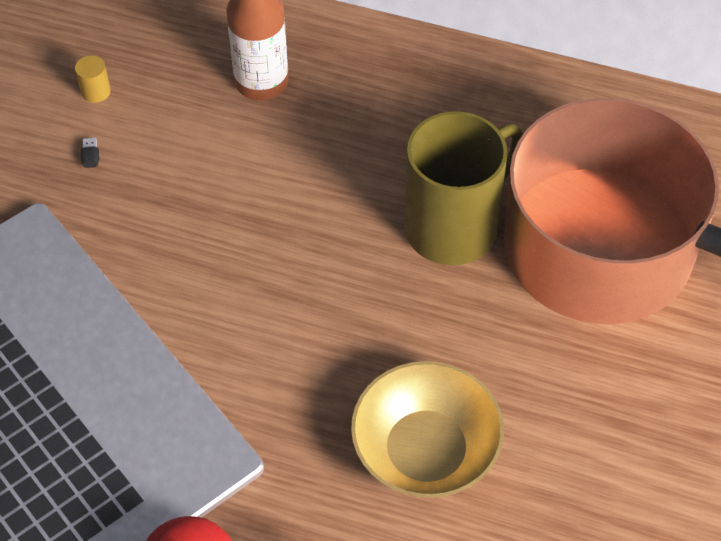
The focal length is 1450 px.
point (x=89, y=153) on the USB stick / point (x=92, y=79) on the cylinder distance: 7 centimeters
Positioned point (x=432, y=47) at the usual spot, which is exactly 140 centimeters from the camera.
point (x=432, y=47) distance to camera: 140 centimeters
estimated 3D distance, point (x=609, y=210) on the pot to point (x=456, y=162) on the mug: 14 centimeters
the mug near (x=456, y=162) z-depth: 127 centimeters
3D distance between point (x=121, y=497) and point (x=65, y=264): 23 centimeters
